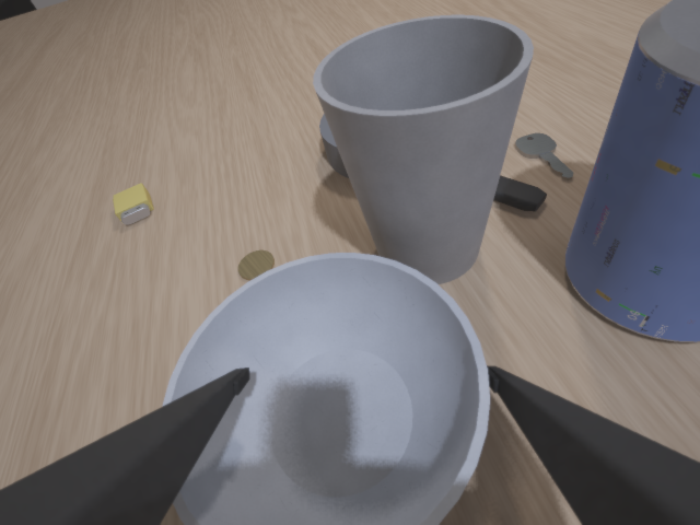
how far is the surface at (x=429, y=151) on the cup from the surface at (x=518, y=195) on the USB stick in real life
11.5 cm
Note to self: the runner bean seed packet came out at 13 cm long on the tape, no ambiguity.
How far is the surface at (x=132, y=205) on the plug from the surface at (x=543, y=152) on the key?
28.4 cm
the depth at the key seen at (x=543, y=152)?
25.1 cm
